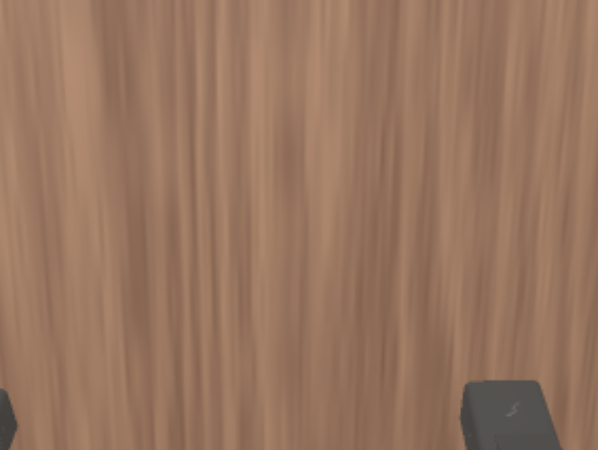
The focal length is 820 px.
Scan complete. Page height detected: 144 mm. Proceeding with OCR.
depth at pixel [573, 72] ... 246 mm
